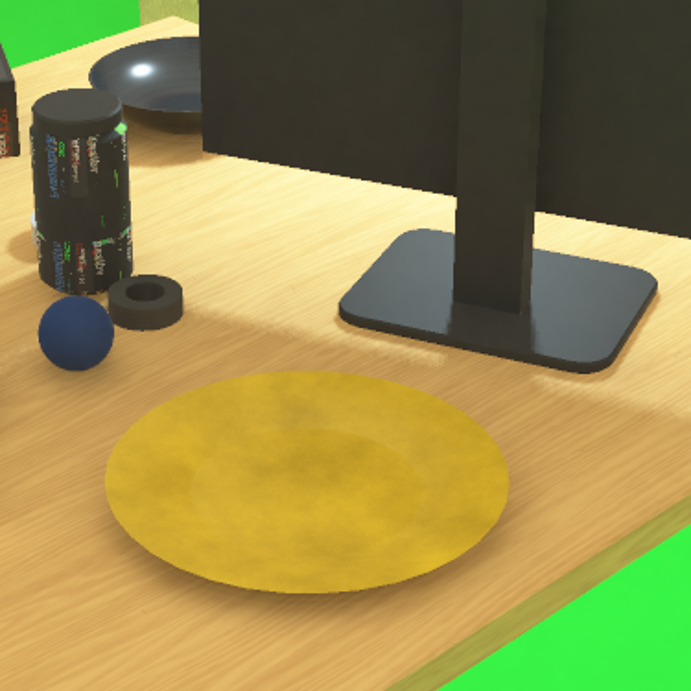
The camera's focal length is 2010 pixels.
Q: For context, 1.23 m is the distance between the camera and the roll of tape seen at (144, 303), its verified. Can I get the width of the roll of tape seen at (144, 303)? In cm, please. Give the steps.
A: Distance: about 123.0 cm (as stated)
Endpoints: (107, 303), (181, 303)
Apparent size = 181 - 107 = 74 px
Real size = distance * apparent size / focal length = 123.0 * 74 / 2010 = 4.5 cm
